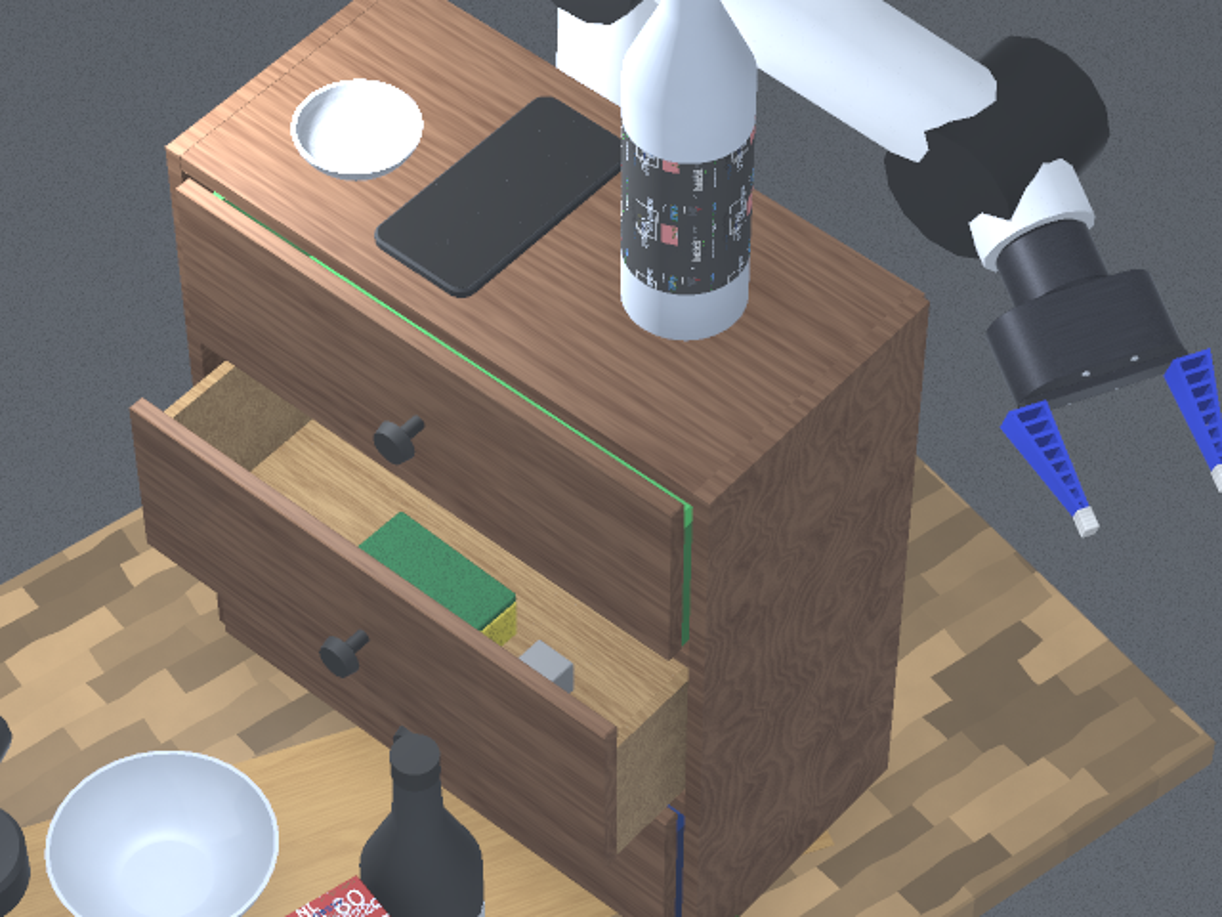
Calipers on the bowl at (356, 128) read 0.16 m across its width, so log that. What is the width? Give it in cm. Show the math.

True size = 16.0 cm (from the question)
Answer: 16.0 cm
